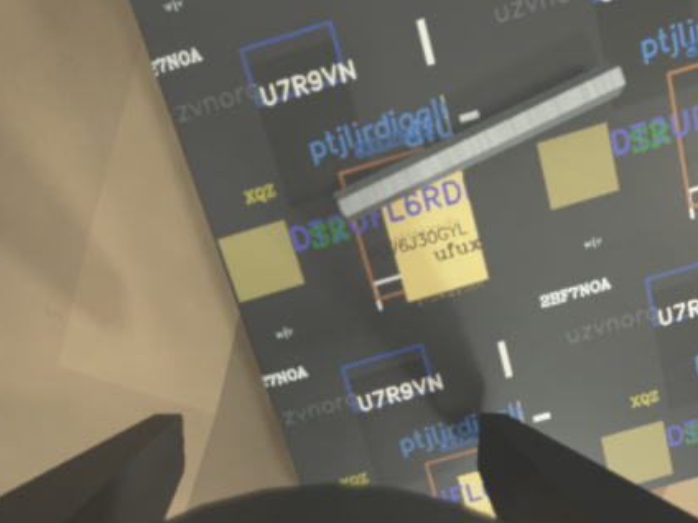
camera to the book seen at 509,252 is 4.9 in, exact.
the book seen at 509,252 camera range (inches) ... 4.9
